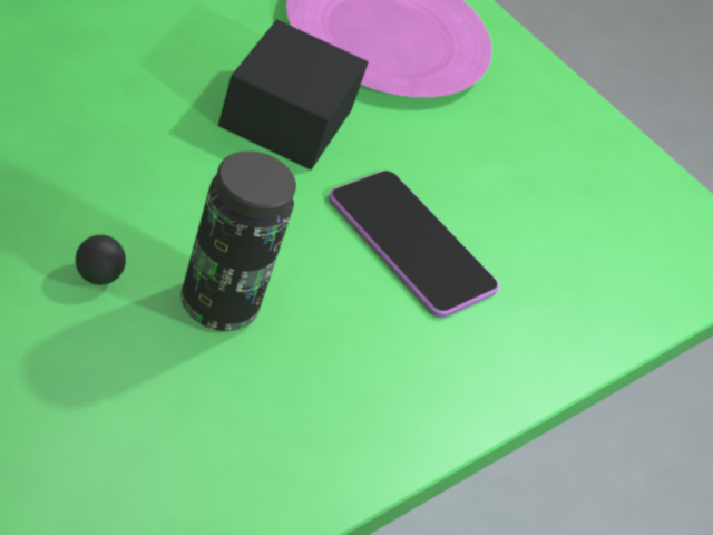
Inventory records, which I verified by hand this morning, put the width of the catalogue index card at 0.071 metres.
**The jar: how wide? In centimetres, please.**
6.2

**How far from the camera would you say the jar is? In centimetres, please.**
105.8

